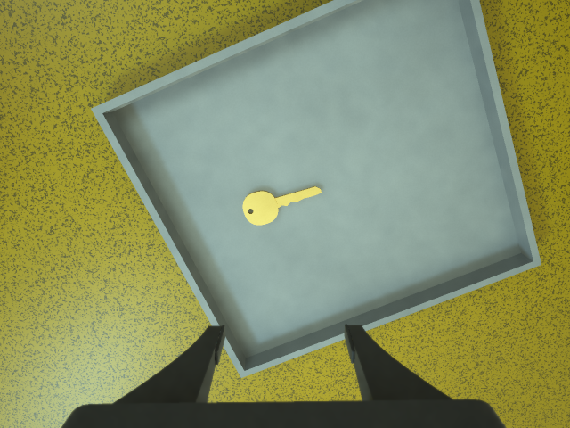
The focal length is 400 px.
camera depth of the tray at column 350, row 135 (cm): 27
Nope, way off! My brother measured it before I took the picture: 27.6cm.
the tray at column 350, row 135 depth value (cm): 27.6
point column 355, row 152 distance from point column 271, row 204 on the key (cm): 7.1
